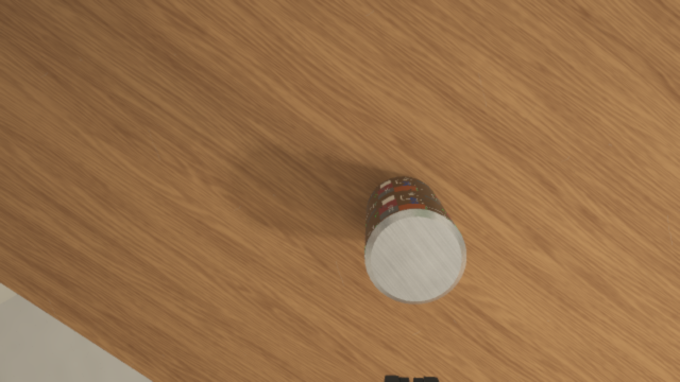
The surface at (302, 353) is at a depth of 439 mm.
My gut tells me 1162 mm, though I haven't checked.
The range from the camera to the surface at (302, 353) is 439 mm.
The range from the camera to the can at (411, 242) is 279 mm.
